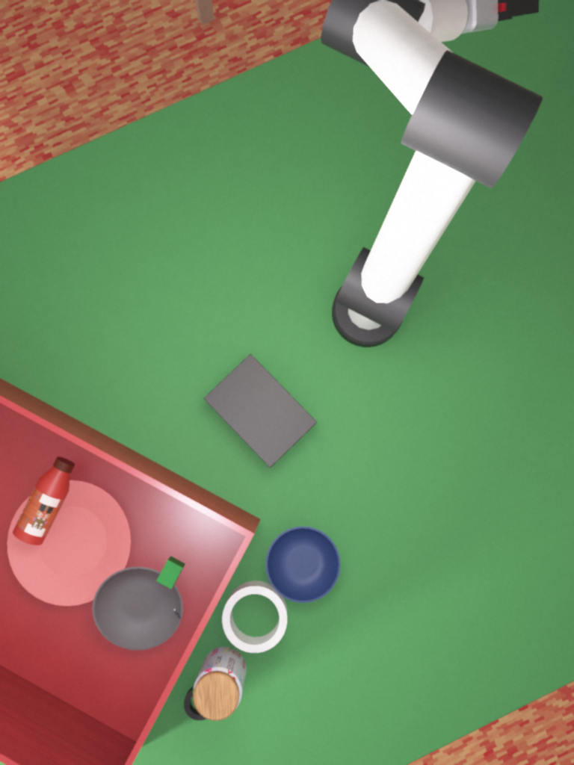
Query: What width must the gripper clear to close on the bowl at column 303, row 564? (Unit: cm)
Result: 11.6 cm, roughly.
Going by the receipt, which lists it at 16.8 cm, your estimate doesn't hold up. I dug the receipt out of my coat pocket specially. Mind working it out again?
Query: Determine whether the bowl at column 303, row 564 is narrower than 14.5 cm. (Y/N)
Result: N
